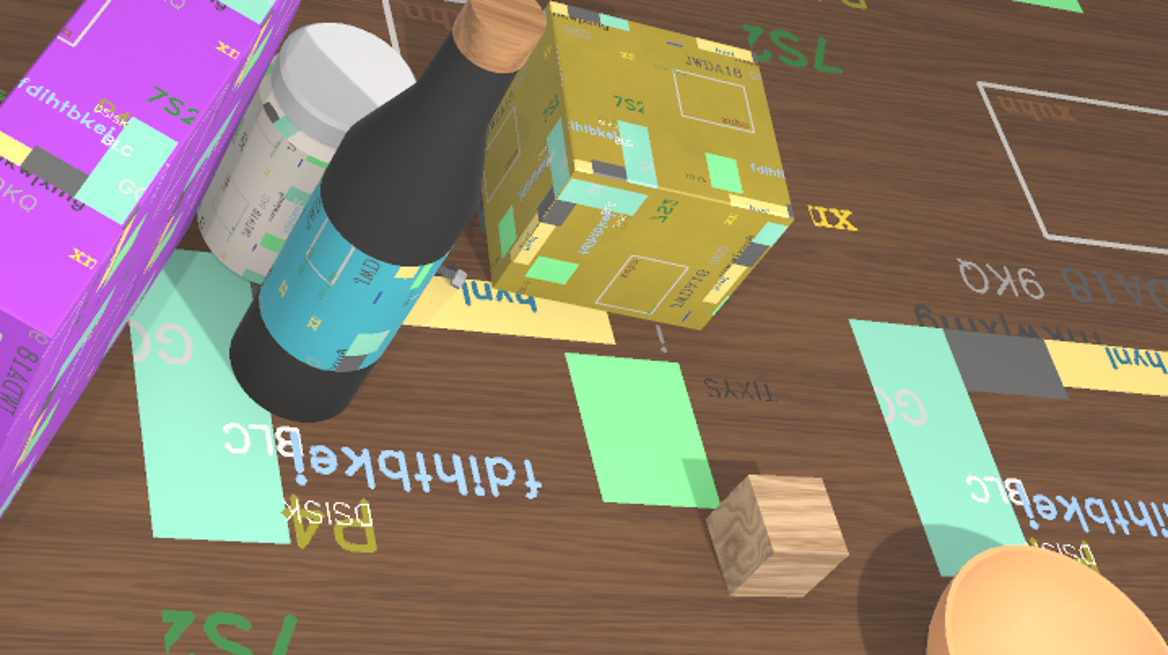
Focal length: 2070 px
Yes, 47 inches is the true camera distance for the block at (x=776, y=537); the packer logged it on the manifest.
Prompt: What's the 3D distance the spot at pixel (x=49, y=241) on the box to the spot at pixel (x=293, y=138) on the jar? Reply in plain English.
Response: It comes to 13.1 inches.

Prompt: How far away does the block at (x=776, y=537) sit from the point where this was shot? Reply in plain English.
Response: It's 47 inches, as stated.

